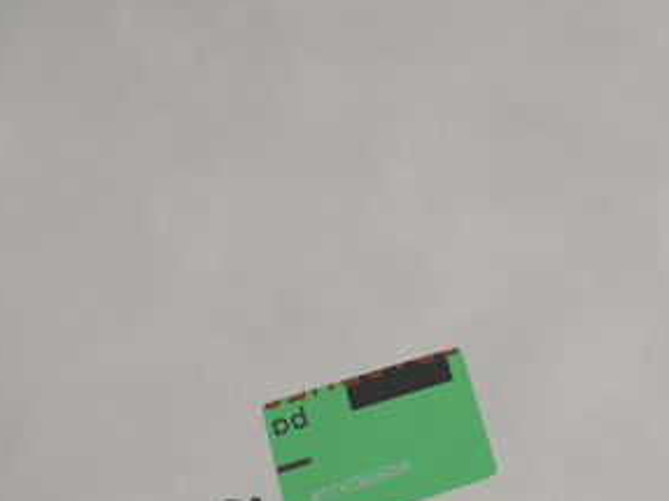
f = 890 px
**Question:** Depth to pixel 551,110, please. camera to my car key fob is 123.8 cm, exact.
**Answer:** 41.3 cm

